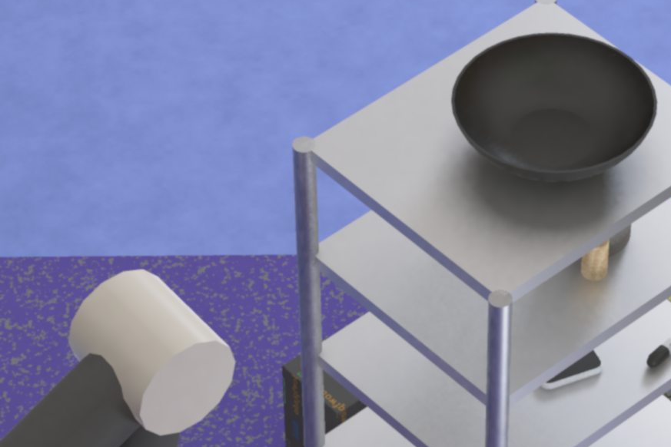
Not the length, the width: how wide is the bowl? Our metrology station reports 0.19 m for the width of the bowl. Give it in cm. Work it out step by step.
Physical span = 19.0 cm, as given
Answer: 19.0 cm
